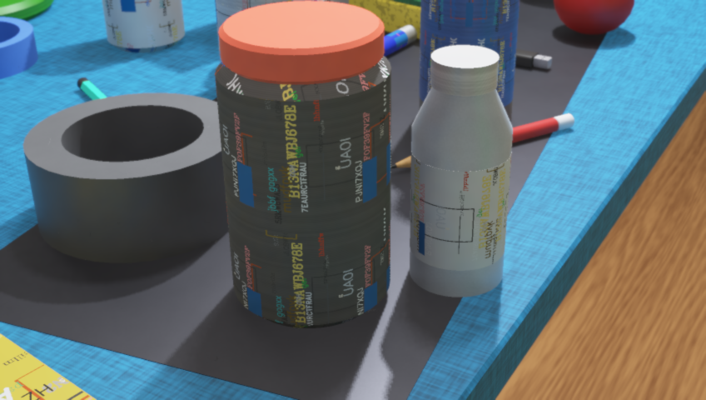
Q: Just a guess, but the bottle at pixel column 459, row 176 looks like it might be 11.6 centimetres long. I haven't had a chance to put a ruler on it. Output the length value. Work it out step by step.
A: Distance ≈ 44.1 cm
Opposite edges: (458, 297), (463, 45)
Apparent size = √((463 − 458)² + (297 − 45)²) = 252 px
Focal length ≈ 950 px
Real size = distance × apparent size ÷ focal length = 44.1 × 252 ÷ 950 = 11.7 cm
